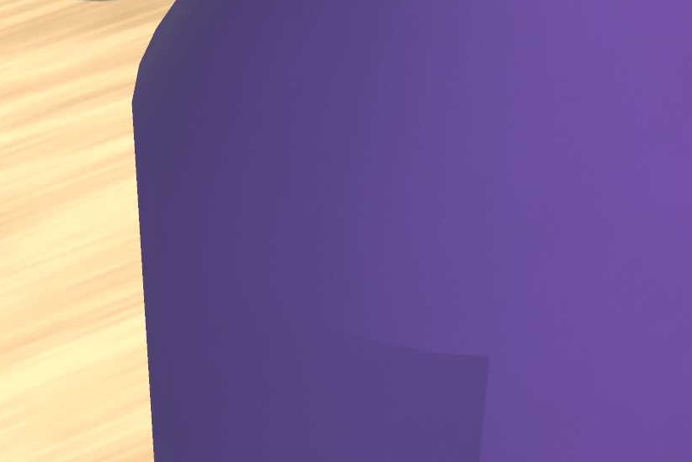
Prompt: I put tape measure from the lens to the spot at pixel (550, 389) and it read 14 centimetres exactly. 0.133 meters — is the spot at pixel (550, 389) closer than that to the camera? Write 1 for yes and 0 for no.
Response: 0

